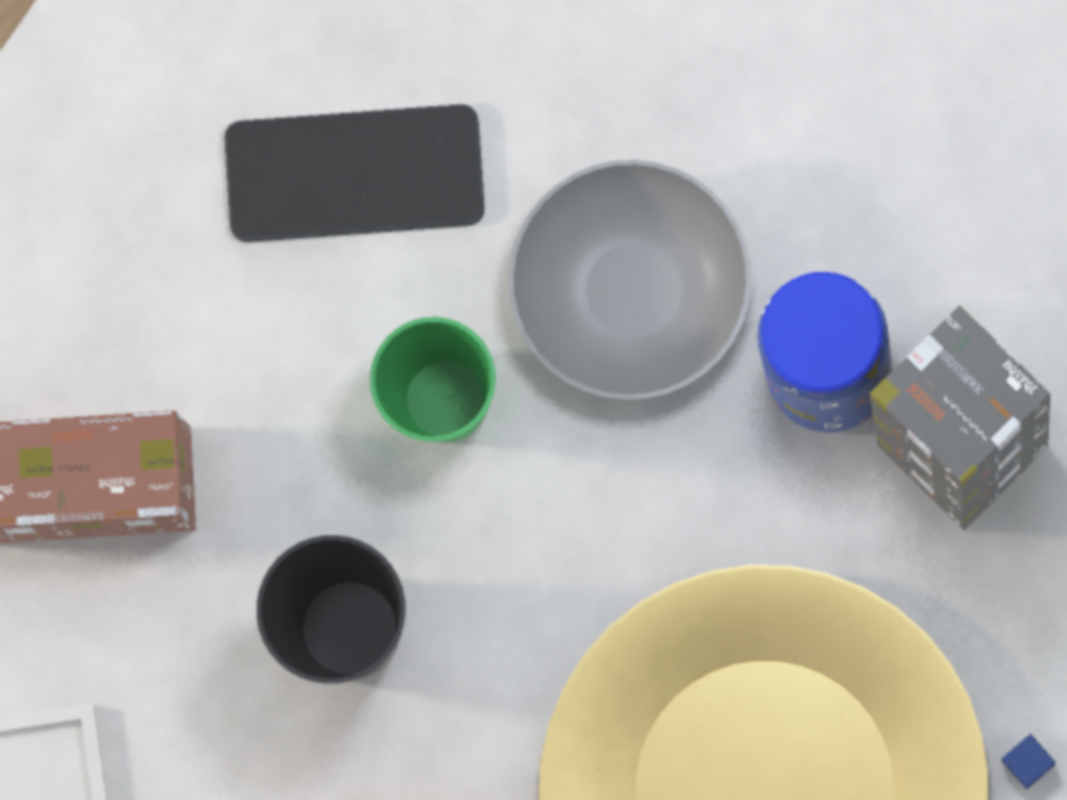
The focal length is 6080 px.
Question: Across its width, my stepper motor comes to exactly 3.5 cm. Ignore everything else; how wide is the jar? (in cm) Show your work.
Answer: Distance ~ 346.0 cm
Endpoints: (763, 367), (889, 335)
Size in pixels = sqrt((889 - 763)**2 + (367 - 335)**2) = 130 px
Actual size = distance * size in pixels / focal length = 346.0 * 130 / 6080 = 7.4 cm
